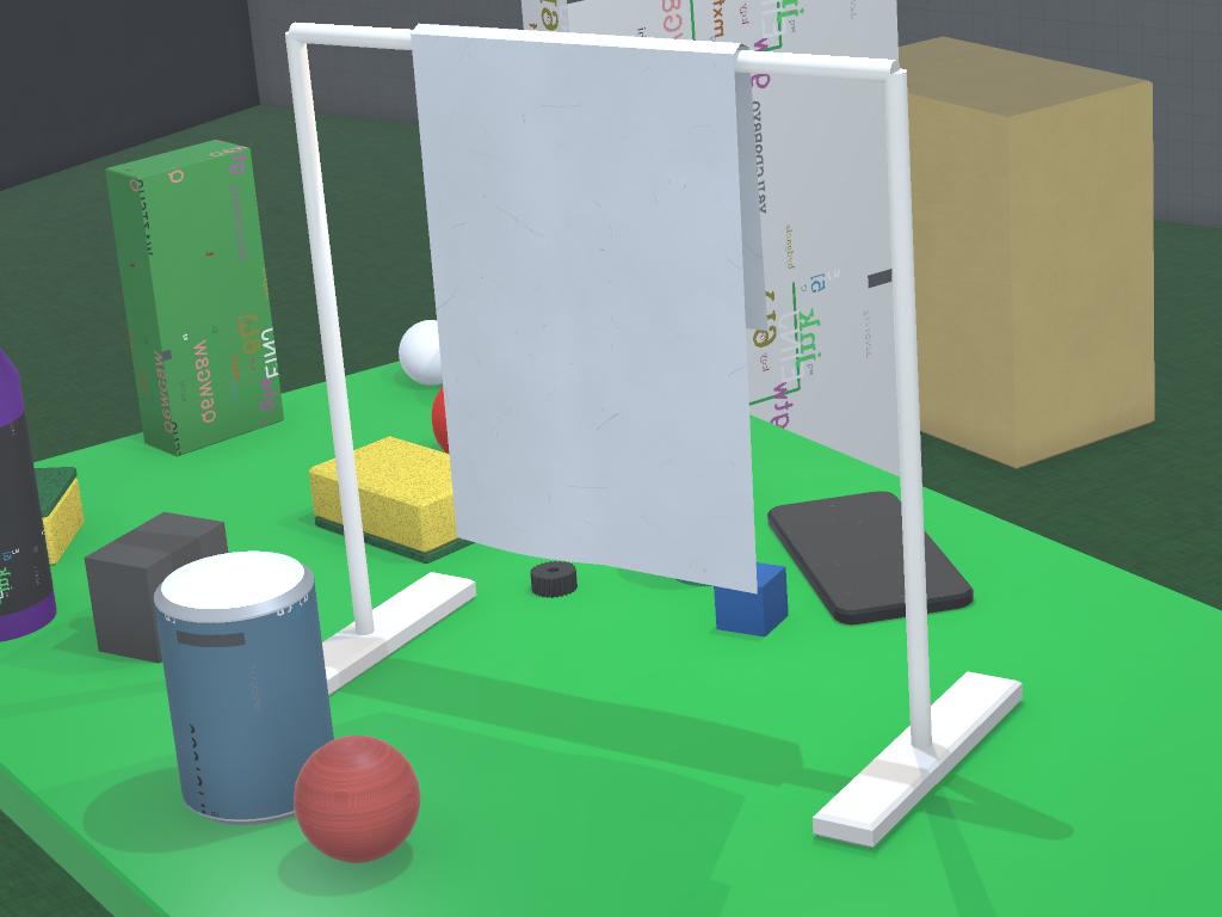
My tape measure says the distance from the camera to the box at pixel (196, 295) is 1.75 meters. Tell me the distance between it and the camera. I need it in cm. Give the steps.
Distance from the camera: about 175.0 cm, as given
No estimate is needed, so the answer is 175.0 cm.
